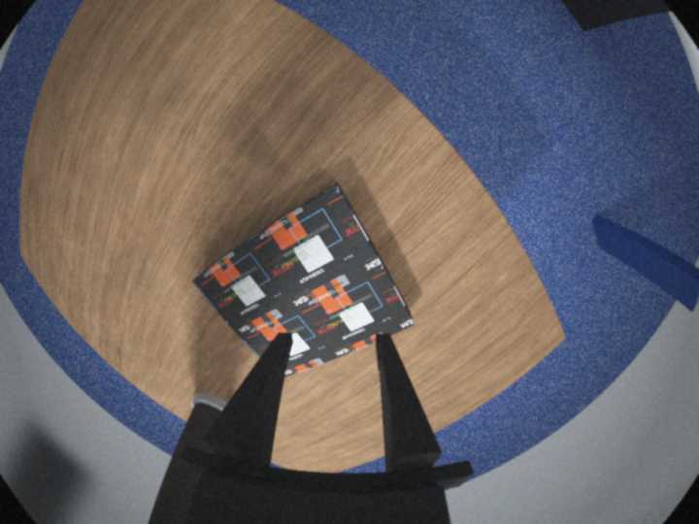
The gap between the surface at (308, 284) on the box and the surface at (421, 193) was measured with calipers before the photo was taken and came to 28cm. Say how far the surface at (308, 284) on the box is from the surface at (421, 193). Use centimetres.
28cm

